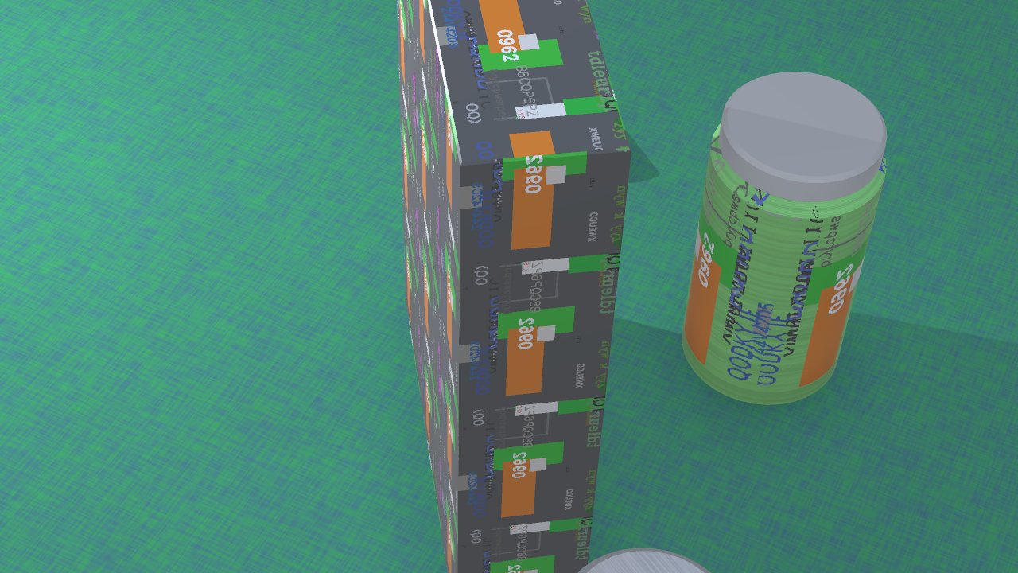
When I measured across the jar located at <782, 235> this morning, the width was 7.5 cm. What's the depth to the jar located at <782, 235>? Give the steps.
Physical span ≈ 7.5 cm, as given
Edge pixels: (699, 217), (863, 258)
Span in the image = √((863 − 699)² + (258 − 217)²) = 169 px
Focal length ≈ 1710 px
Depth = focal length × physical span ÷ span in the image = 1710 × 7.5 ÷ 169 = 75.9 cm
